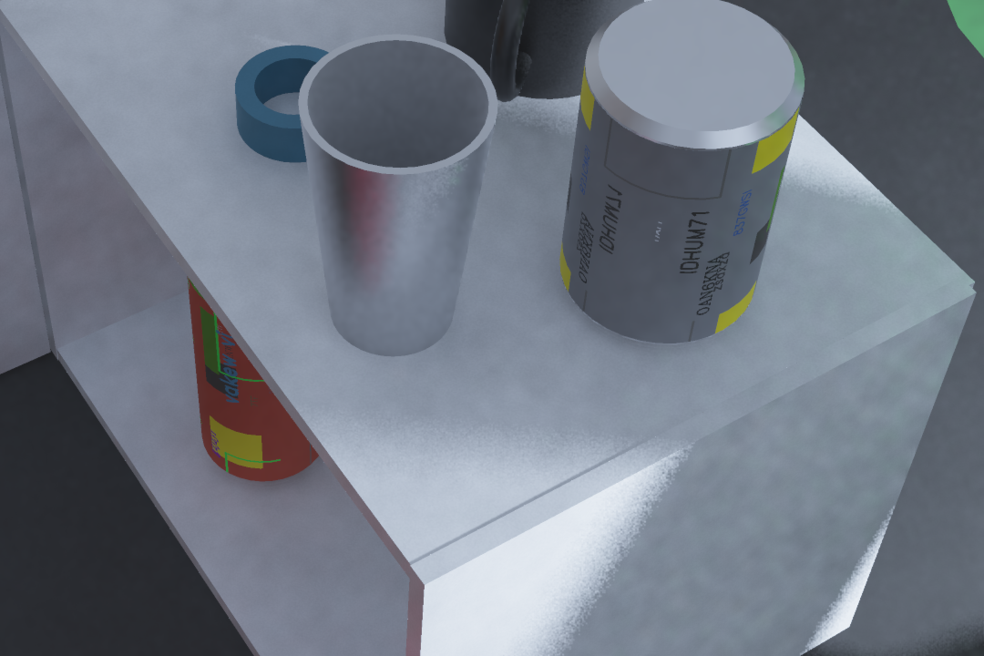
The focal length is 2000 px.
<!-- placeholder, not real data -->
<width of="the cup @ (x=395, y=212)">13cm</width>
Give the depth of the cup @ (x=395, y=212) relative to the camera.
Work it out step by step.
Physical size: about 5.8 cm
Endpoints: (313, 207), (482, 181)
Apparent size = sqrt((482 - 313)^2 + (207 - 181)^2) = 171 px
Depth = focal length * physical size / apparent size = 2000 * 5.8 / 171 = 67.8 cm
